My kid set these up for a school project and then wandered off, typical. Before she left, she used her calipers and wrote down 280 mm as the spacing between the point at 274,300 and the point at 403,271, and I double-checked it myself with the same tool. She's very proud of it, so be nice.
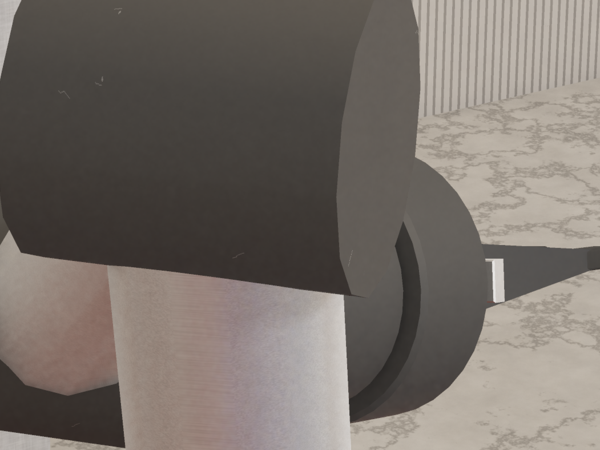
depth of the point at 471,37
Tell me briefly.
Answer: The point at 471,37 is at a depth of 4925 mm.
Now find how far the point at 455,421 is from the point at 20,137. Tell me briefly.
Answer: From the point at 20,137 to the point at 455,421 it is 3282 mm.
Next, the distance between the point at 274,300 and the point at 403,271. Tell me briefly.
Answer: From the point at 274,300 to the point at 403,271 it is 280 mm.
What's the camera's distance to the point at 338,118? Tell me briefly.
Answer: The z-distance from the camera to the point at 338,118 is 583 mm.
